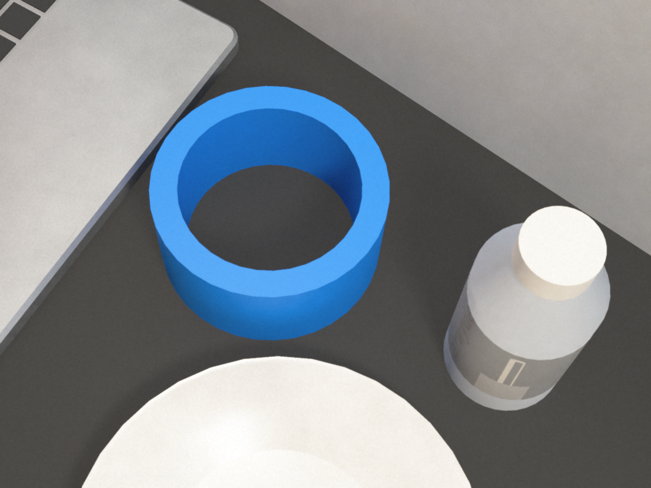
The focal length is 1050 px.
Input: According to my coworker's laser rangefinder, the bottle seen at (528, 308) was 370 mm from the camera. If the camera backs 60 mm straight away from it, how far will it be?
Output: 430 mm
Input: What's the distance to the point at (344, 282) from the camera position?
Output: 427 mm
